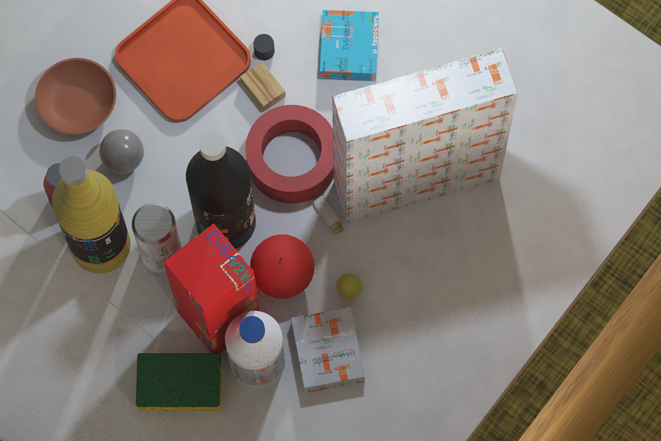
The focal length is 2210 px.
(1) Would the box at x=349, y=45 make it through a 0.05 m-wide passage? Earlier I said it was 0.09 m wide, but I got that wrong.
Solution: Nope.
